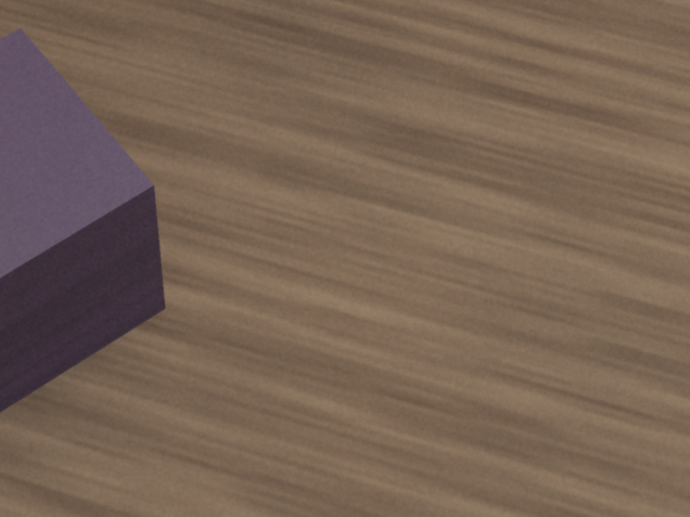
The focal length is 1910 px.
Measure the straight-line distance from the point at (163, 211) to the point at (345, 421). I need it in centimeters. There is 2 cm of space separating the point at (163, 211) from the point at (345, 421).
From what you told me, 2 cm.
